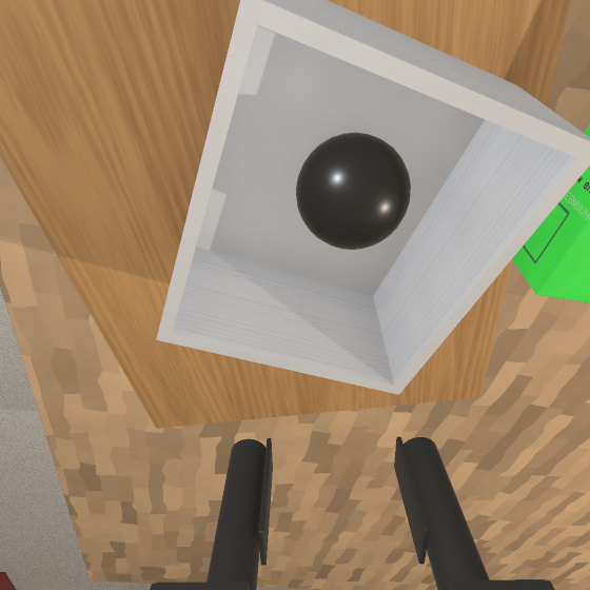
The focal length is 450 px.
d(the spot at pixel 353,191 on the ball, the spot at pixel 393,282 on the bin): 112 mm
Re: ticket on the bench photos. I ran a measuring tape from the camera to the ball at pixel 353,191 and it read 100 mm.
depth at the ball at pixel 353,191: 100 mm
